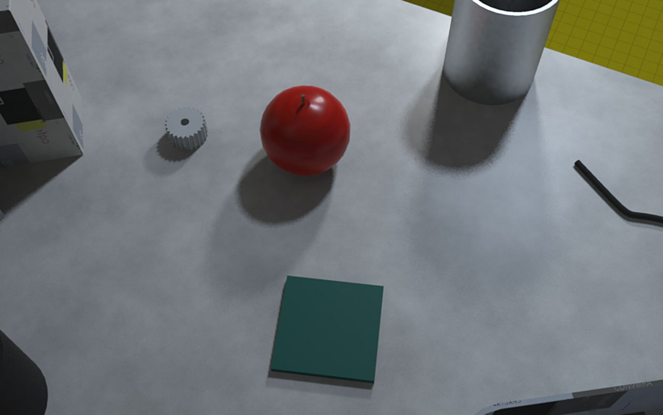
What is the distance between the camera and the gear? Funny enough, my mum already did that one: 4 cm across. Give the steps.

Physical size ≈ 4.0 cm (from the question)
Edges: (167, 134), (205, 122)
Size in the image = √((205 − 167)² + (134 − 122)²) = 40 px
Focal length ≈ 730 px
Distance = focal length × physical size ÷ size in the image = 730 × 4.0 ÷ 40 = 73.0 cm
